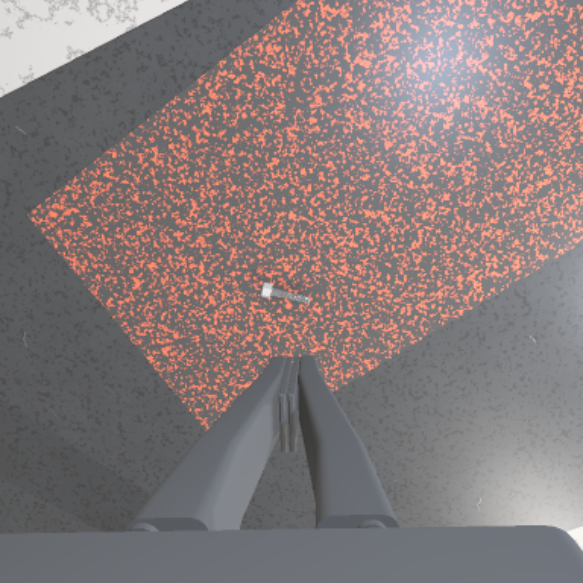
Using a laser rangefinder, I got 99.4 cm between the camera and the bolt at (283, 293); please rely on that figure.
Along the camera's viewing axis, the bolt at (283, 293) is 99.4 cm out.
